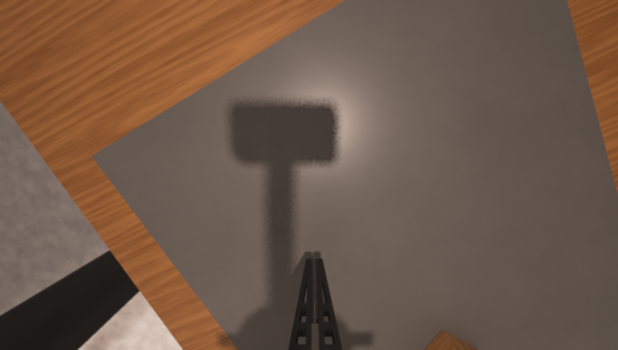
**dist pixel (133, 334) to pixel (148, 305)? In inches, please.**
7.8

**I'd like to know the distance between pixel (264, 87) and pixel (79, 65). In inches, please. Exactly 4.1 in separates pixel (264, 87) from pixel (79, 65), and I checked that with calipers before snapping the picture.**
4.1

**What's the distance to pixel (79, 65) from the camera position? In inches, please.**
4.7

